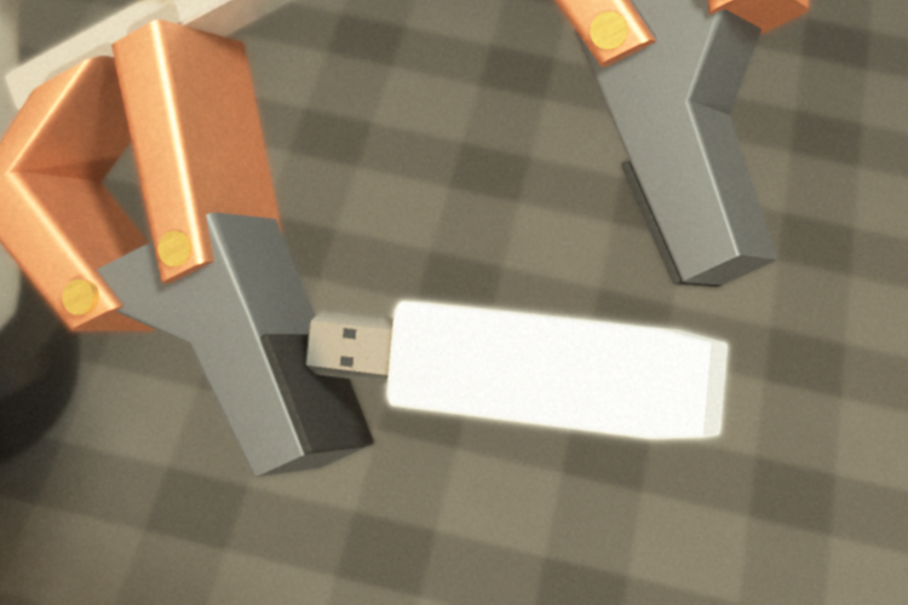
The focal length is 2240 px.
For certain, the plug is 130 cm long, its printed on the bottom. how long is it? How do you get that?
130 cm can't be right, so I'll go by the picture.
Depth ≈ 27.5 cm
Edges: (308, 345), (723, 390)
Span in pixels = √((723 - 308)² + (390 - 345)²) = 417 px
True span = depth × span in pixels / focal length = 27.5 × 417 / 2240 = 5.1 cm
